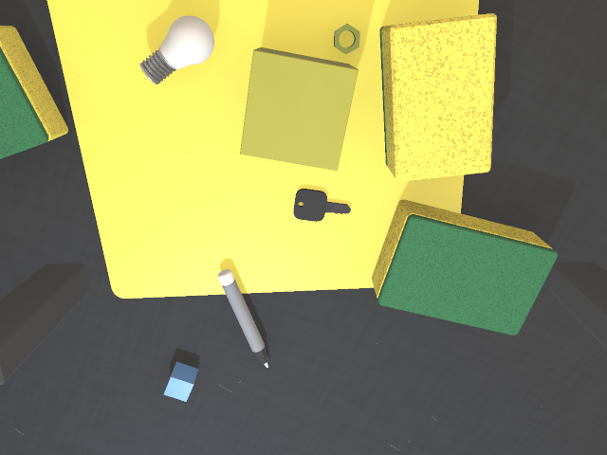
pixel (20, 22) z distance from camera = 0.309 m
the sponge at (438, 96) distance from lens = 0.289 m
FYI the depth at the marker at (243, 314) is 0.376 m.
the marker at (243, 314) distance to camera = 0.376 m
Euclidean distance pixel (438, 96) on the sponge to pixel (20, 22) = 0.27 m
